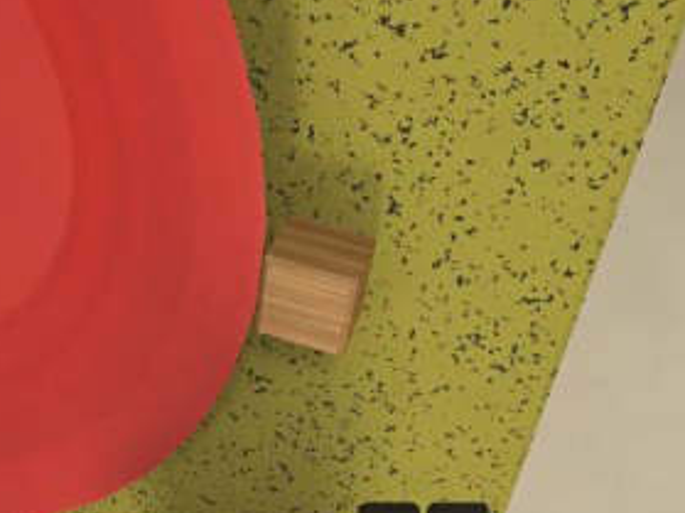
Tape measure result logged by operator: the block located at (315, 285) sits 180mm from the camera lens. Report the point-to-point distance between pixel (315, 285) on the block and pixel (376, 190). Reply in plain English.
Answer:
24mm
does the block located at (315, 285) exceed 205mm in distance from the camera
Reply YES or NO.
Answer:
NO.
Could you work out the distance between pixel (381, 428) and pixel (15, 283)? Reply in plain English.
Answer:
It comes to 96mm.
